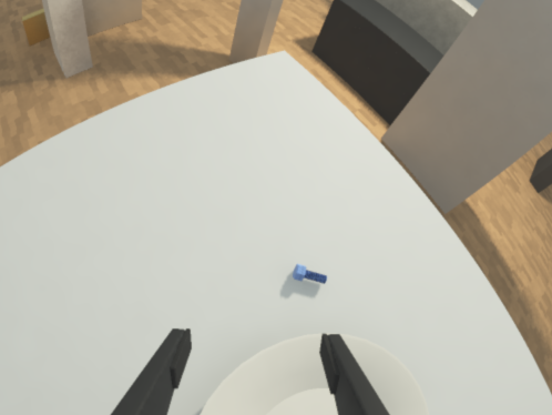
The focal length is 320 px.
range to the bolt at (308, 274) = 263 mm
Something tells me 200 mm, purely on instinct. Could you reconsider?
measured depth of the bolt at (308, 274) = 263 mm
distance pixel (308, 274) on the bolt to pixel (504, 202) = 2273 mm
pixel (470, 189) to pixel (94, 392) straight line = 1690 mm
